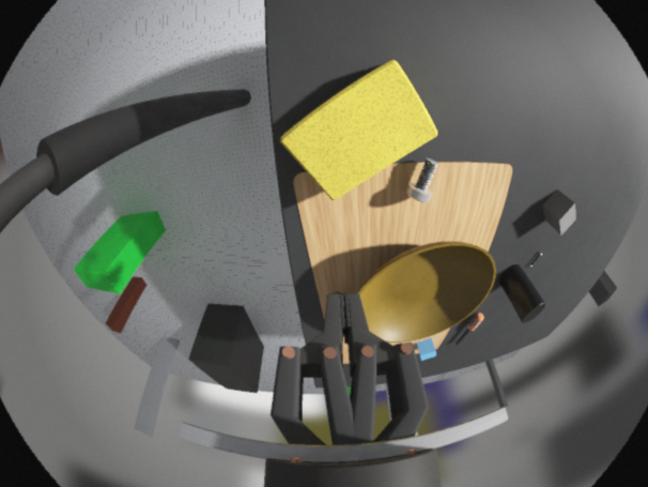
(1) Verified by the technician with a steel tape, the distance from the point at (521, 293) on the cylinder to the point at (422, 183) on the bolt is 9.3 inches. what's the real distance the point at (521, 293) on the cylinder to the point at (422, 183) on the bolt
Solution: 9.3 inches
